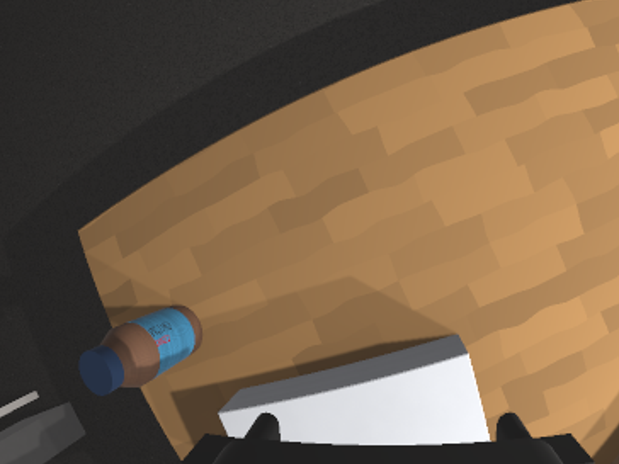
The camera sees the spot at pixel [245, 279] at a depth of 317 millimetres.
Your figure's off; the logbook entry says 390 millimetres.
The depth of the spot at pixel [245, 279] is 390 millimetres.
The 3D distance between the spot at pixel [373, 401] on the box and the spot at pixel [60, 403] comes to 2236 millimetres.
